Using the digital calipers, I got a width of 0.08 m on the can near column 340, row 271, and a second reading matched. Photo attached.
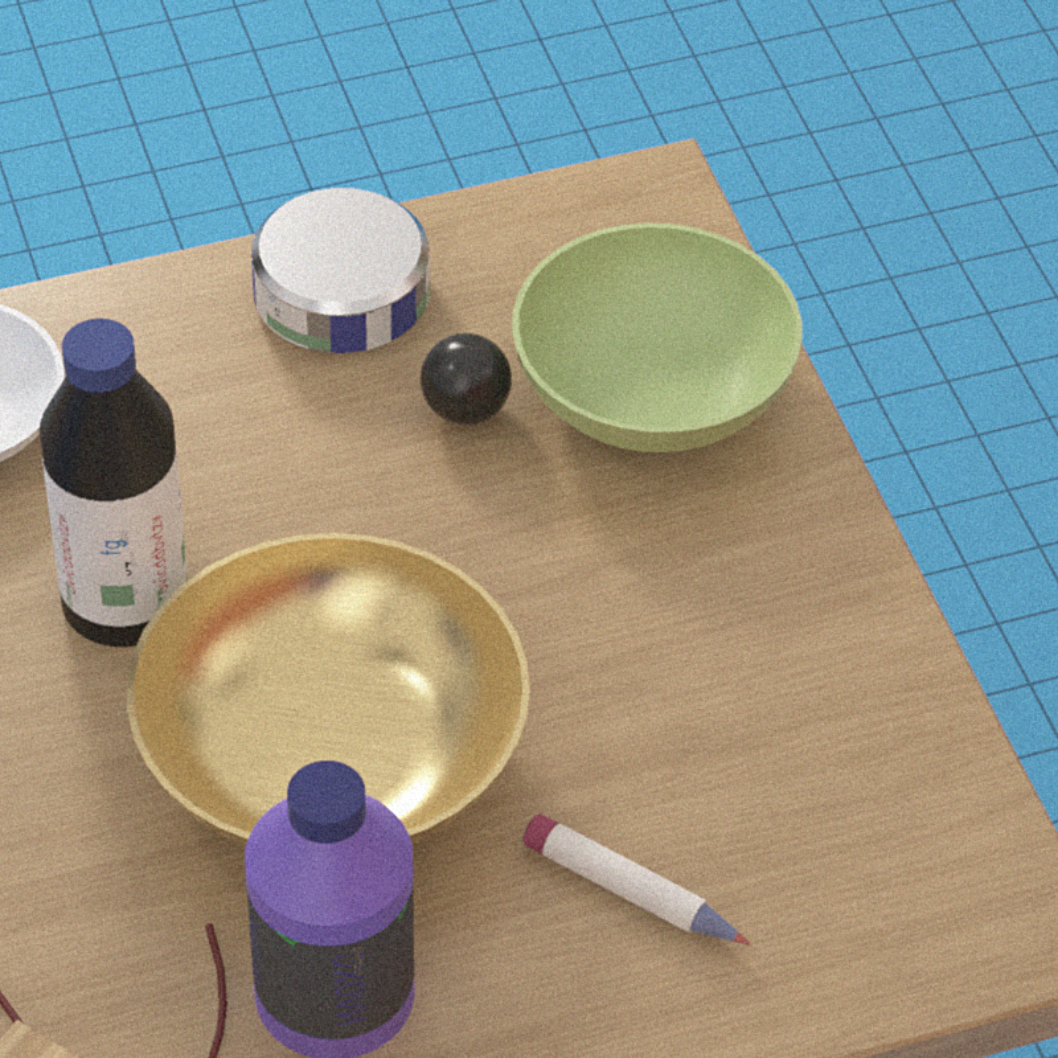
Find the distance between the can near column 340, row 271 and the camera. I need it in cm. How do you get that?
Real size ≈ 8.0 cm (your figure)
Endpoints: (251, 271), (429, 271)
Apparent size = 429 - 251 = 178 px
Focal length ≈ 3560 px
Distance from the camera = focal length × real size / apparent size = 3560 × 8.0 / 178 = 160.0 cm
